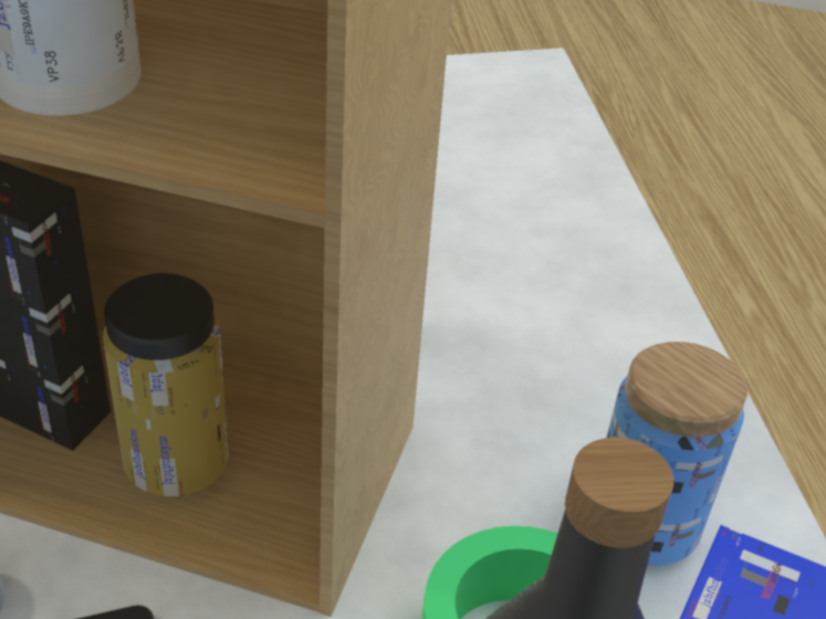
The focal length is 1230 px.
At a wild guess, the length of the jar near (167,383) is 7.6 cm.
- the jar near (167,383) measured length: 13.6 cm
